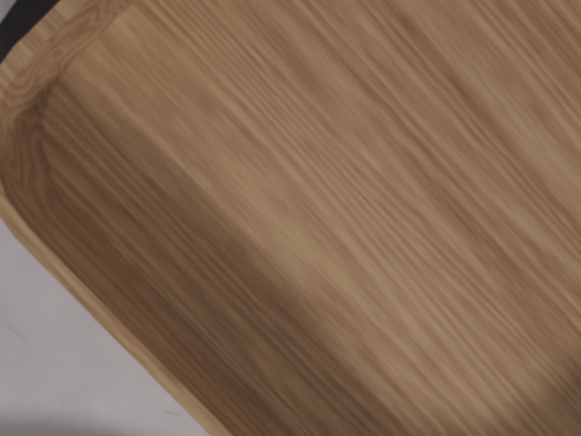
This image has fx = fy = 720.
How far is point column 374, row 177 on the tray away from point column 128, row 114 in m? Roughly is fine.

I get 0.08 meters.

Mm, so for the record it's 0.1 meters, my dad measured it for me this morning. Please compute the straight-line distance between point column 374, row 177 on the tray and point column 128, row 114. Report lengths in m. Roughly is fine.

0.1 meters, going by the figure you gave.

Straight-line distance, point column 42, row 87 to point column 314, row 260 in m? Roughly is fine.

I get 0.12 meters.

